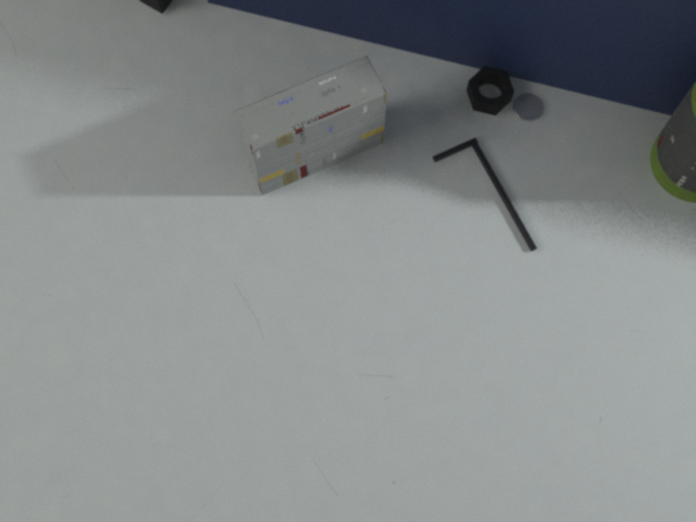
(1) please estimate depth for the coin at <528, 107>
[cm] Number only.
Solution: 64.7
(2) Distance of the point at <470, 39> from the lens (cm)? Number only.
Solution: 62.7
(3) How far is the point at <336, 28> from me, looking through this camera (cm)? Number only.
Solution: 65.9
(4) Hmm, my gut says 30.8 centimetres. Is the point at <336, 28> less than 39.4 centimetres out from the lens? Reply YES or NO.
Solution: NO
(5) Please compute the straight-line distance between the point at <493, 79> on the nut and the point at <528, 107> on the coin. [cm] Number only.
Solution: 2.8
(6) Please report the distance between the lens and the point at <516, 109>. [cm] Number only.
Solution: 64.7
